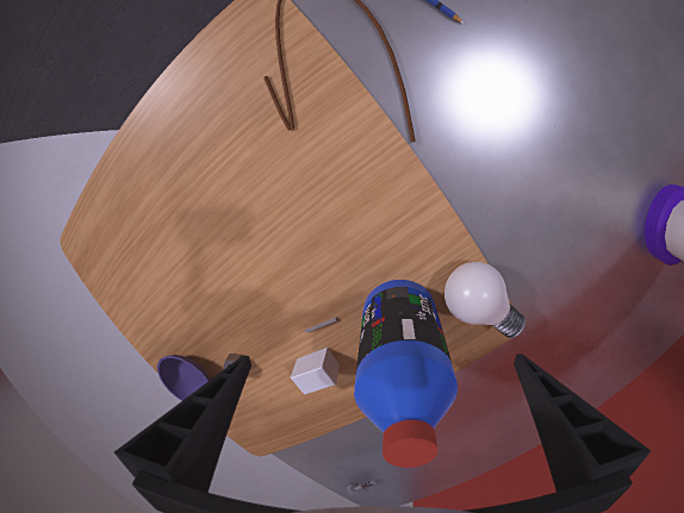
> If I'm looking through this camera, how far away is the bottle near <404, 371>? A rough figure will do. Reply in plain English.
7 inches from the camera.
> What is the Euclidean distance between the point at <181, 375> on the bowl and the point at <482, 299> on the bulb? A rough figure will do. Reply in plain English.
Straight line: 14 inches.
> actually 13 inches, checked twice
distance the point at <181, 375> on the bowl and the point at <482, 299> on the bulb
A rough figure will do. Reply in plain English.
I get 13 inches.
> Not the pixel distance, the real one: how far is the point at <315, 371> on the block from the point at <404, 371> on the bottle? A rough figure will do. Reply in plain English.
I get 5 inches.
